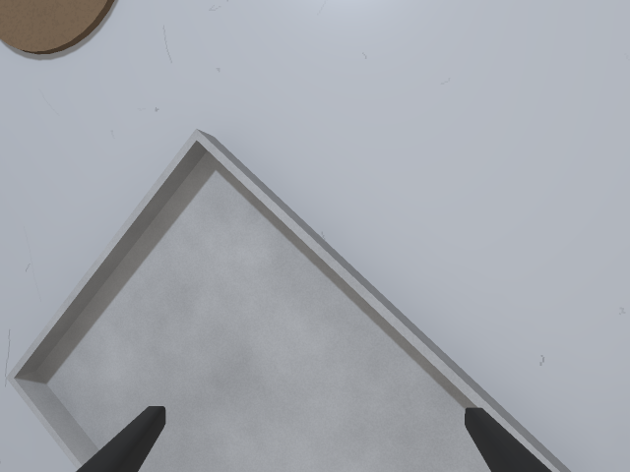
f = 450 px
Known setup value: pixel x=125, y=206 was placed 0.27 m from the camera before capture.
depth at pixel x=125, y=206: 0.27 m
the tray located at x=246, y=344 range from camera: 0.244 m
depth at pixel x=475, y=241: 0.215 m
